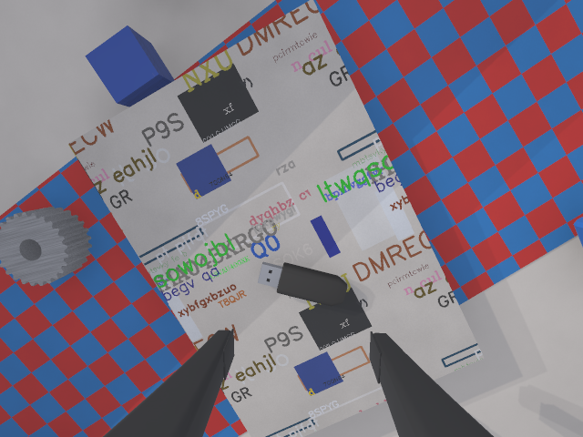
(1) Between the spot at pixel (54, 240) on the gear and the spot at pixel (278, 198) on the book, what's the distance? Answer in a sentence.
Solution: The distance is about 13.9 cm.
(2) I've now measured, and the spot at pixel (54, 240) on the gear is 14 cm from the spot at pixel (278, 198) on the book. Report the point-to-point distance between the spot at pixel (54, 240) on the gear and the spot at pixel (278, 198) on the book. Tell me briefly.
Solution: 14 cm
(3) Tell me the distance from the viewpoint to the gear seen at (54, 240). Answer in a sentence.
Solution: The camera is 20.7 cm from the gear seen at (54, 240).
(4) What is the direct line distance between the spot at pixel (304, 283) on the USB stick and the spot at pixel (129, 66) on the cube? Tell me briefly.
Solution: Straight line: 15.3 cm.
